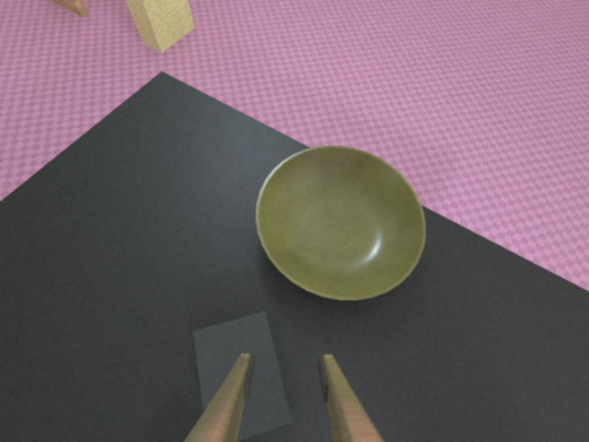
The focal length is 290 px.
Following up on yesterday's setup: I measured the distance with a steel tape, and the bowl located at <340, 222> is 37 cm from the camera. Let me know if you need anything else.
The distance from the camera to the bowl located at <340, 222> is 37 cm.
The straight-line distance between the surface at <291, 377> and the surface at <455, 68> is 196.4 cm.
